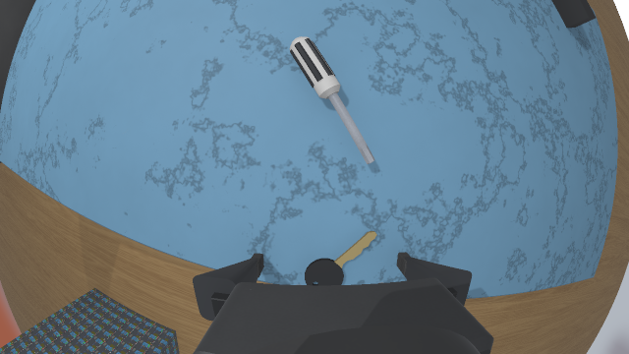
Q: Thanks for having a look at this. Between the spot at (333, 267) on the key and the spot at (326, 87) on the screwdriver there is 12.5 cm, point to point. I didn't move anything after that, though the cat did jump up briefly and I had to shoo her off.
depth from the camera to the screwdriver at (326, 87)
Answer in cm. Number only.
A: 14.2
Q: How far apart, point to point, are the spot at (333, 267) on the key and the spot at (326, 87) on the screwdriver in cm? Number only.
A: 12.5
